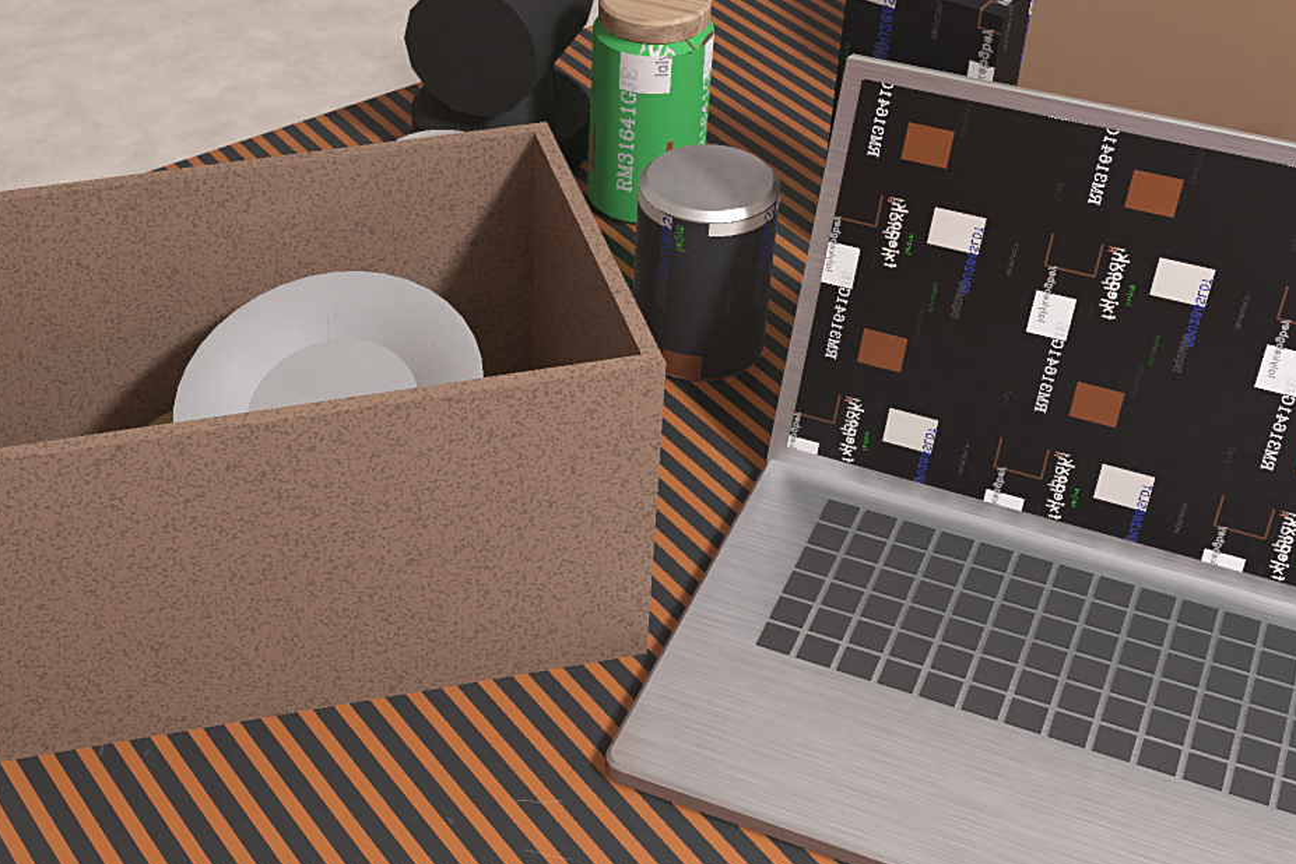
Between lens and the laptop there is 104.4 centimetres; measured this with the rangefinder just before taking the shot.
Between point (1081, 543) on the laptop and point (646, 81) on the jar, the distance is 40.4 centimetres.
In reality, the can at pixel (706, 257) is 7.9 centimetres wide.
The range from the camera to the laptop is 104.4 centimetres.
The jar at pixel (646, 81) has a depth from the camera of 123.8 centimetres.
